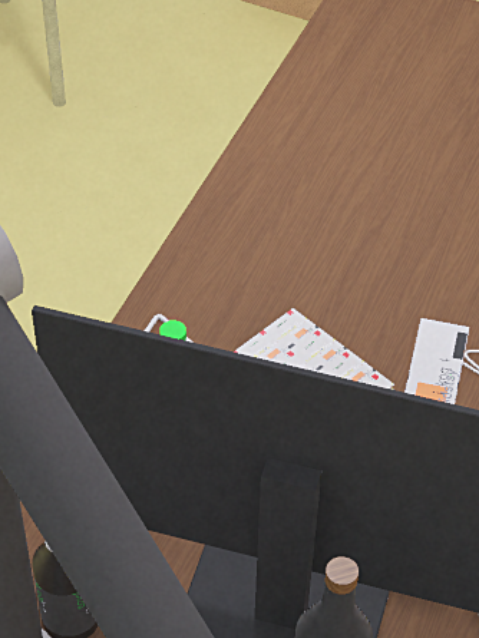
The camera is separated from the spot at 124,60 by 3.44 meters.
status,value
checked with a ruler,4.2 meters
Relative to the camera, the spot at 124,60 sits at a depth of 4.2 meters.
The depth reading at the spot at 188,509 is 1.94 meters.
